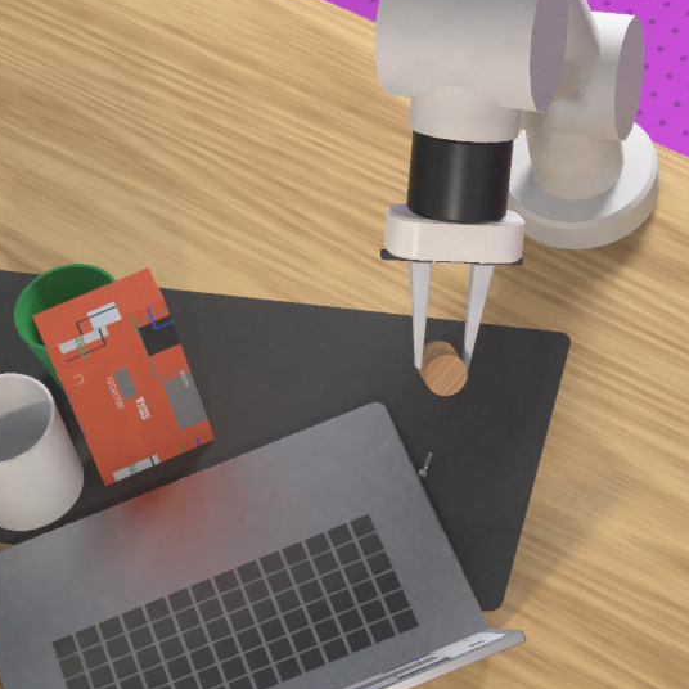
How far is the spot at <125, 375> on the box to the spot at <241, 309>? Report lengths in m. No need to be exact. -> 0.2 metres.
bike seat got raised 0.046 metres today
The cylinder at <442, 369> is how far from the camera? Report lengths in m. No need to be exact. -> 1.9 metres.
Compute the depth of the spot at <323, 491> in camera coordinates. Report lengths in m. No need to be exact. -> 2.1 metres.
